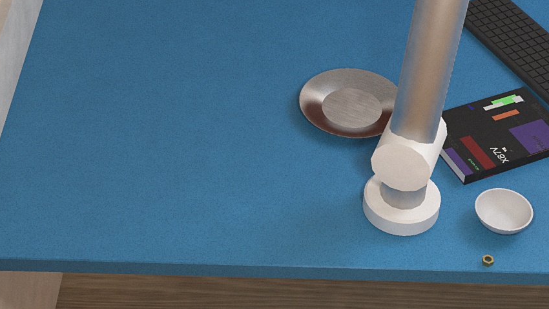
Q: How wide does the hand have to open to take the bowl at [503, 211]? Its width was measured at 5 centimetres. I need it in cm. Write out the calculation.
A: True span = 5.0 cm, as given
There's nothing to calculate: the width is 5.0 cm.
